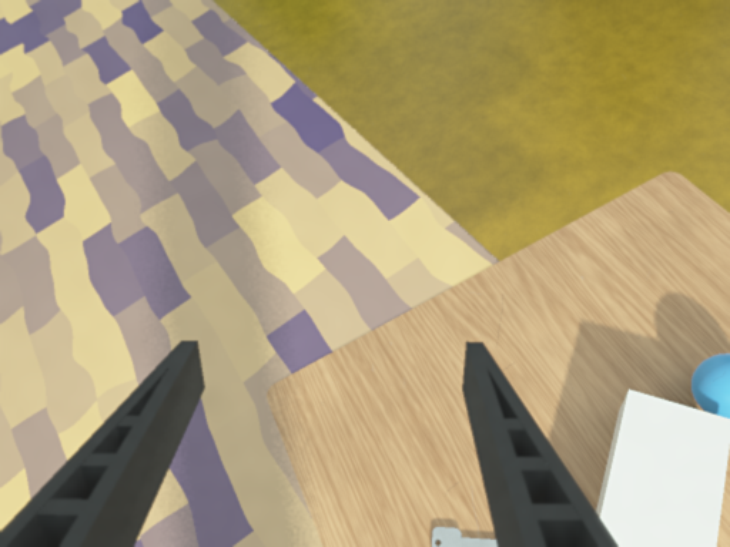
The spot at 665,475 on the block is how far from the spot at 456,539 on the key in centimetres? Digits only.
13
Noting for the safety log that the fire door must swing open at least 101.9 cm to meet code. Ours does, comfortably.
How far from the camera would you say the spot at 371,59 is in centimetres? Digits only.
208.8
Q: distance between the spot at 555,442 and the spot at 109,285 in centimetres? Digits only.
43.1
